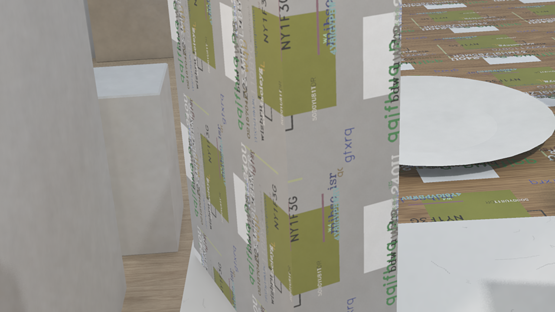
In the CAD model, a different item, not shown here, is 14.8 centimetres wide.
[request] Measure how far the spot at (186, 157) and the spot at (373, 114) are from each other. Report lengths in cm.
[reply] 19.4 cm
